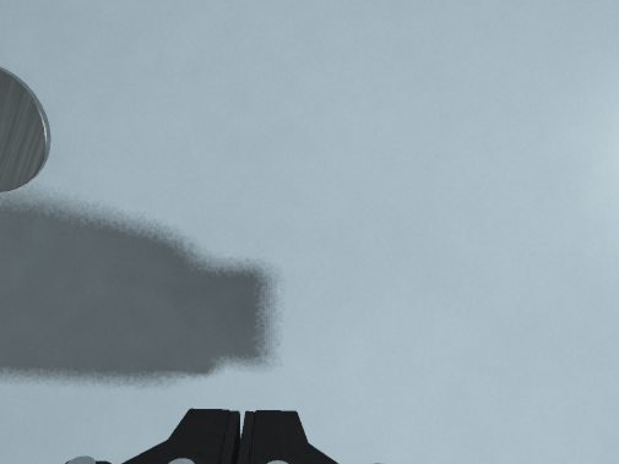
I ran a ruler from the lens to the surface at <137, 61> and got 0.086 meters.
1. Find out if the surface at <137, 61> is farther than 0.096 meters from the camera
No
